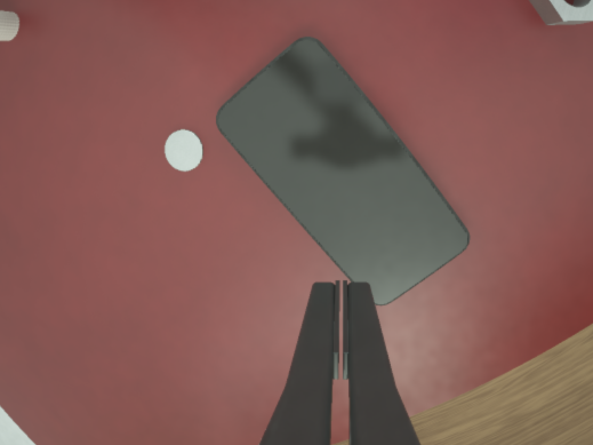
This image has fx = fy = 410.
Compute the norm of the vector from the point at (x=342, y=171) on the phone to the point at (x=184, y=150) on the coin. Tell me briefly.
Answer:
Around 88 millimetres, point to point.
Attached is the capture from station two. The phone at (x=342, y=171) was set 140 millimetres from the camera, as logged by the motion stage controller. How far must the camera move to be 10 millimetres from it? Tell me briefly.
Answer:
It works out to 130 millimetres.
